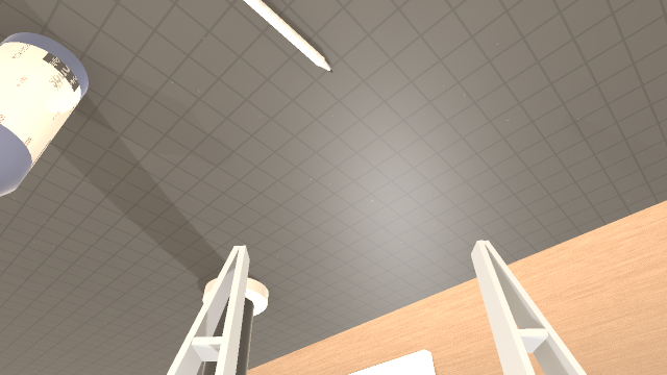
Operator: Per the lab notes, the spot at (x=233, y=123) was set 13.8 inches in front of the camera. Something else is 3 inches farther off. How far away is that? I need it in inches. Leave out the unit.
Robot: 16.8
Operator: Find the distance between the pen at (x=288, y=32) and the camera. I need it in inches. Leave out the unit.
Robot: 11.2
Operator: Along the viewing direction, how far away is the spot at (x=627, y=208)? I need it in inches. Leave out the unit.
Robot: 17.8
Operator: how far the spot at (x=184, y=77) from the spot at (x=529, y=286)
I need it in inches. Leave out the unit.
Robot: 89.5
